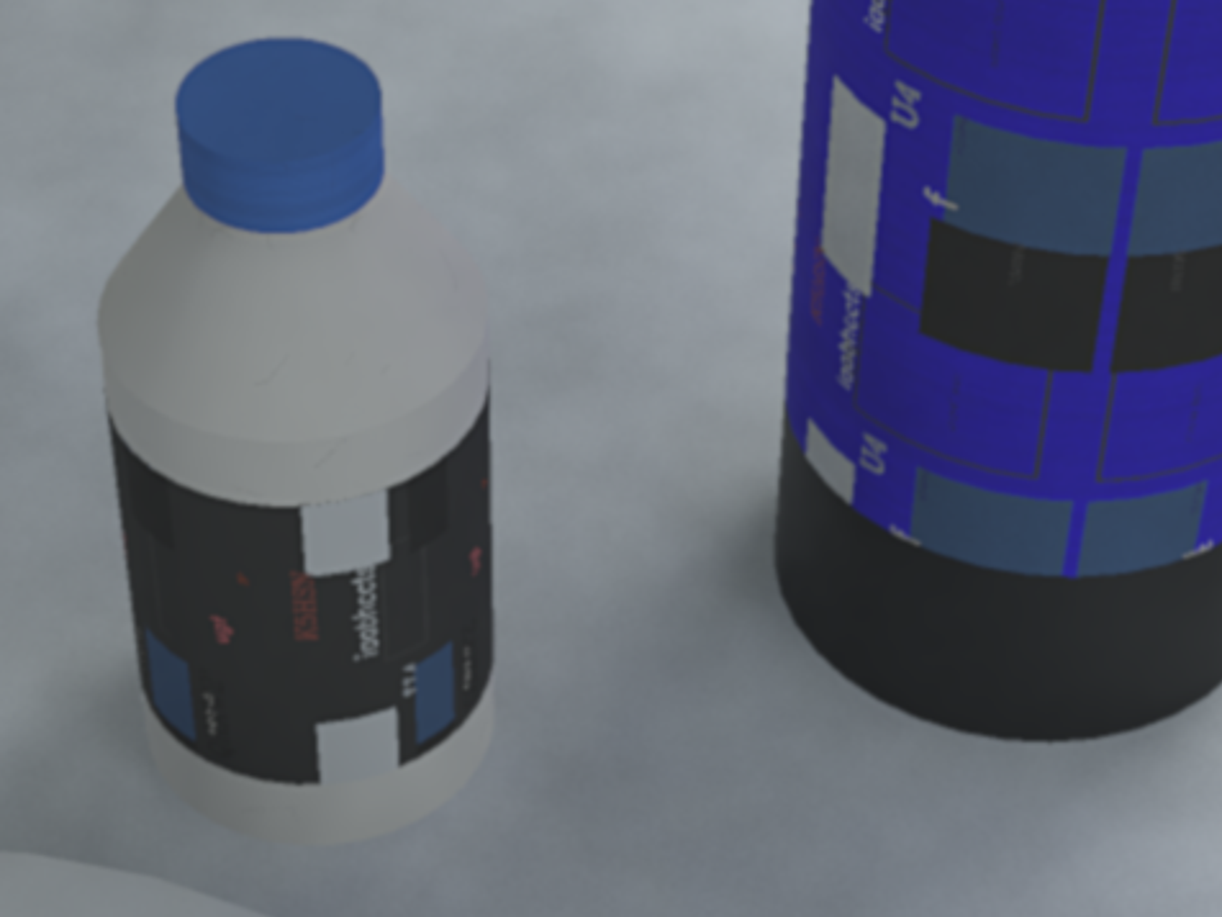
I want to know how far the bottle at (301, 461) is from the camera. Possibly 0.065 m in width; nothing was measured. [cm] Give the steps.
Actual span ≈ 5.8 cm
Edge pixels: (110, 447), (487, 433)
Apparent span = √((487 - 110)² + (447 - 433)²) = 377 px
Focal length ≈ 3370 px
Depth = focal length · actual span / apparent span = 3370 · 5.8 / 377 = 51.8 cm
